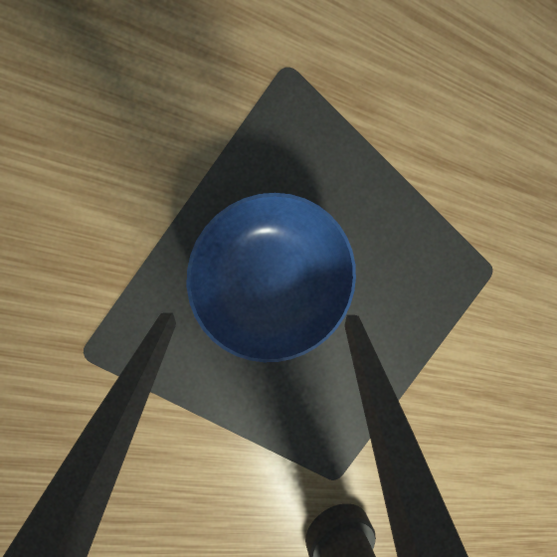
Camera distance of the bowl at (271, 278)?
27.9 centimetres
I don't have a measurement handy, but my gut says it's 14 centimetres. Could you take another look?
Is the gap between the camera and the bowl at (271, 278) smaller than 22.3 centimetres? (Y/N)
N
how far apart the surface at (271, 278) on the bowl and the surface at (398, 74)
23.9 centimetres
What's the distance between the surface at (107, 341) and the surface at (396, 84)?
37.8 centimetres
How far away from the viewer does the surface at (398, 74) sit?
27.3 centimetres
